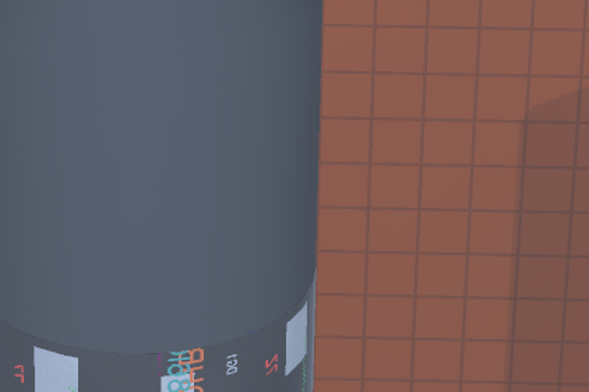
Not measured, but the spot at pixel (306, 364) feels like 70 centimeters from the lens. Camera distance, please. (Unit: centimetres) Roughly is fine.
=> about 83 centimeters
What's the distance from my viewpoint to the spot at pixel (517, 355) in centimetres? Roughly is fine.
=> about 99 centimeters
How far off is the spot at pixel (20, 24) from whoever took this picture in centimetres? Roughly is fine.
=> about 76 centimeters
